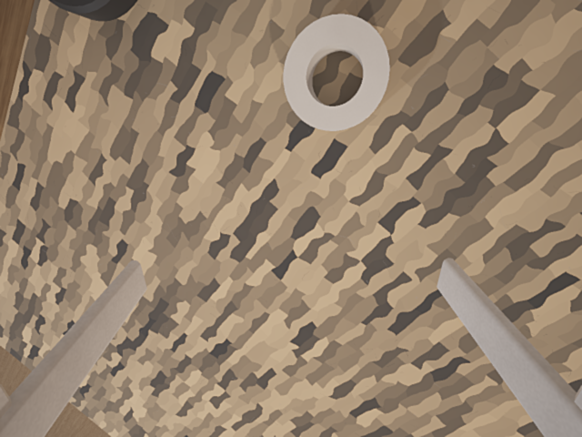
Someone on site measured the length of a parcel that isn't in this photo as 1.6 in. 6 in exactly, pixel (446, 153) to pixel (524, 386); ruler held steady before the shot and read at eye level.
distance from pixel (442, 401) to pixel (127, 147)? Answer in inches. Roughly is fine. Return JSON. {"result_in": 14}
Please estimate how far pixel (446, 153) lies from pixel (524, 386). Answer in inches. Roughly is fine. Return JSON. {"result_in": 6}
